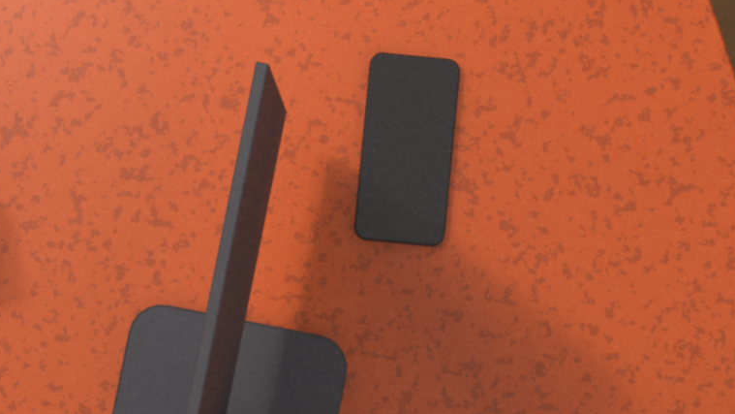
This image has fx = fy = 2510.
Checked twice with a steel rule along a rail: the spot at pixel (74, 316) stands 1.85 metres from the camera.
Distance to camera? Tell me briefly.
It's 1.85 metres away.
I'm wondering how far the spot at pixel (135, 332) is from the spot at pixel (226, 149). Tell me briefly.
0.15 metres
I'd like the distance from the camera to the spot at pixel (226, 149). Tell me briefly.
The camera is 1.86 metres from the spot at pixel (226, 149).
